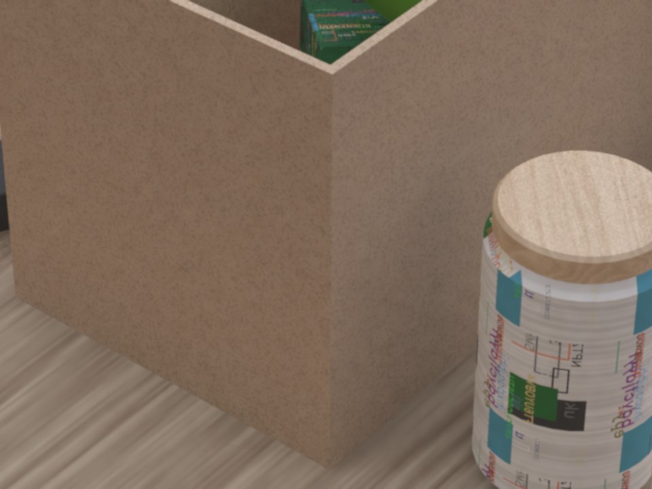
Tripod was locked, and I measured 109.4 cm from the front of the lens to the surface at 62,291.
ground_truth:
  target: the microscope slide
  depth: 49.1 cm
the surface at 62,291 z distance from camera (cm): 109.4
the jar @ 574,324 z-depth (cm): 95
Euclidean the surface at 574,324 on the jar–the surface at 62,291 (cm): 25.1
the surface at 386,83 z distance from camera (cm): 94.8
